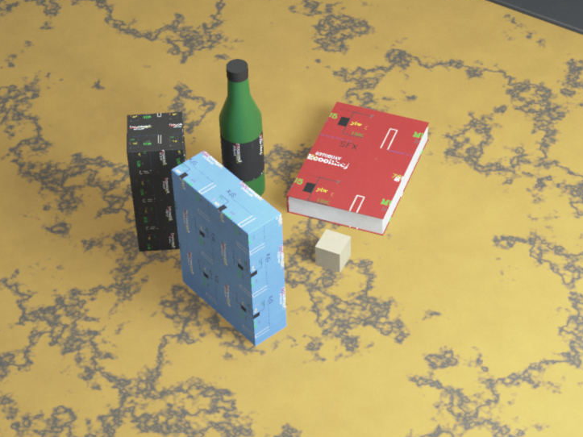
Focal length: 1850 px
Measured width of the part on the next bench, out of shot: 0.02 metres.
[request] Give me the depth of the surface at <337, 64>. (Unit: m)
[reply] 2.87
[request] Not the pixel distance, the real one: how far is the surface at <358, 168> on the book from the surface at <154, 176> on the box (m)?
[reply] 0.32
